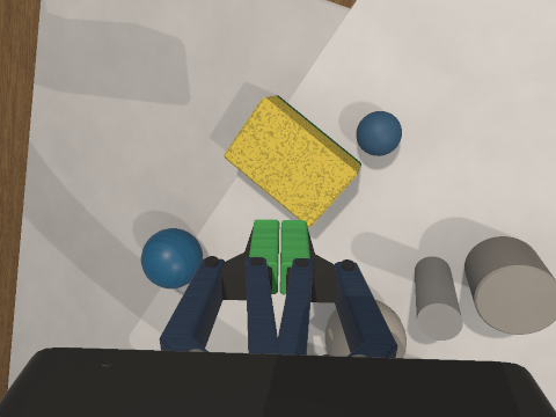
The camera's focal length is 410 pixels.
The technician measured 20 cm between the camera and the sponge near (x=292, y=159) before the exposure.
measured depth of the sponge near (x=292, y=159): 20 cm
